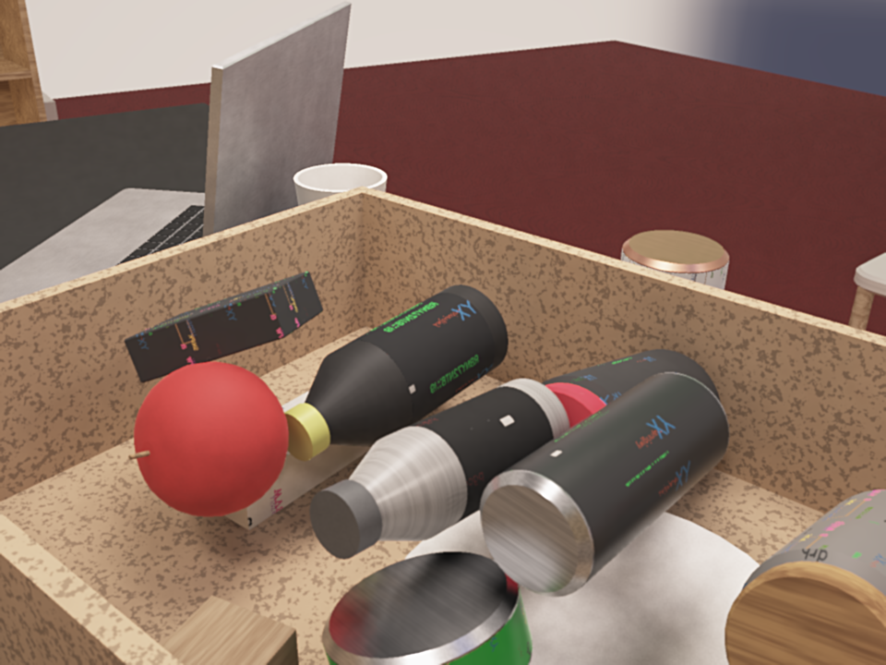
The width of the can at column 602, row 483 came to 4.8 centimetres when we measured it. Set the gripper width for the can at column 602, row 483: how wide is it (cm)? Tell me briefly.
4.8 centimetres wide.

